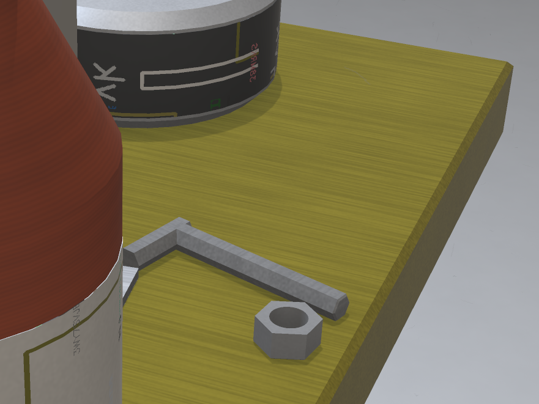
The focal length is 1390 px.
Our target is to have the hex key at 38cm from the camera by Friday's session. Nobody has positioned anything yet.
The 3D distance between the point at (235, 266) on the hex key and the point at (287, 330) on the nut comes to 3cm.
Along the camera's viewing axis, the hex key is 33cm out.
